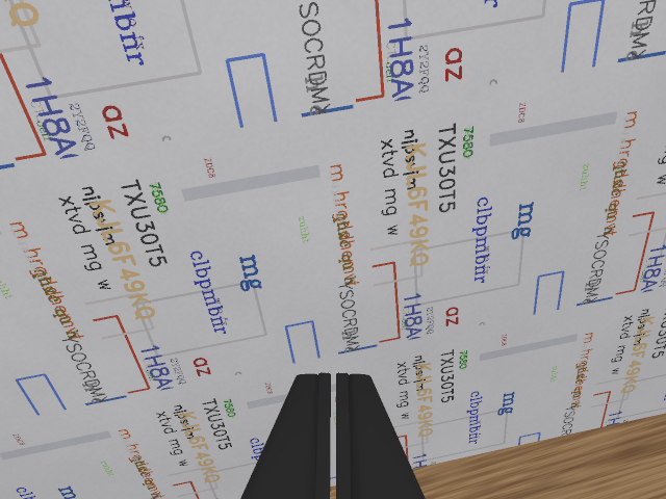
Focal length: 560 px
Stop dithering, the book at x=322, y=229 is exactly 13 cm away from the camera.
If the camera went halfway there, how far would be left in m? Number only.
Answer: 0.065
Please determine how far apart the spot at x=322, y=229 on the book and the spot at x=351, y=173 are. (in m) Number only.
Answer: 0.015
